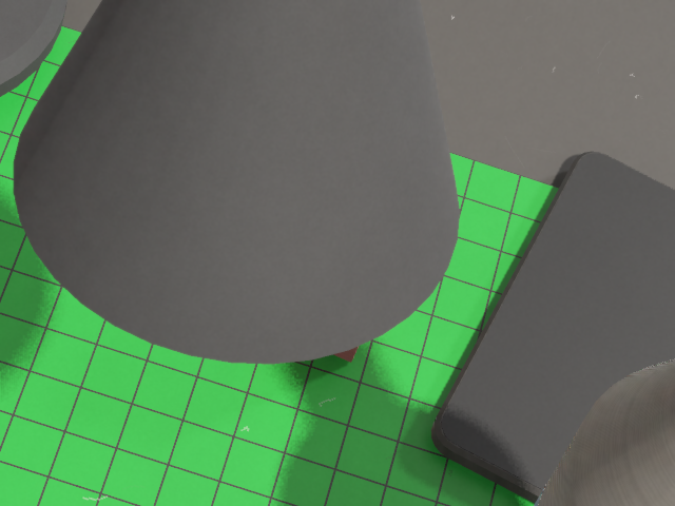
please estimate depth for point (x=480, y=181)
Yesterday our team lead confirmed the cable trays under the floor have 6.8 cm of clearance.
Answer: Approximately 90.6 cm
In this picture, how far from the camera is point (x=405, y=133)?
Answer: Approximately 51.9 cm
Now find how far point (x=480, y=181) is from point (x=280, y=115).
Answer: Approximately 41.3 cm
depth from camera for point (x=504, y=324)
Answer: Approximately 86.5 cm
